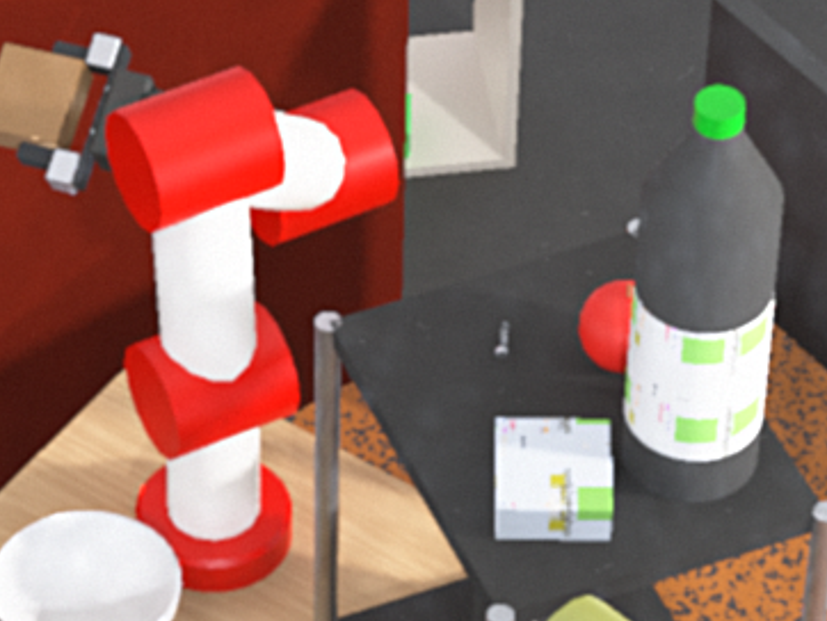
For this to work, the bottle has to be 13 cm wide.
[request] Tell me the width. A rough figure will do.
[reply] 9 cm, roughly.
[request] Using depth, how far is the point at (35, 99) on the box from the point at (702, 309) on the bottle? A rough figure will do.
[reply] About 72 cm apart.
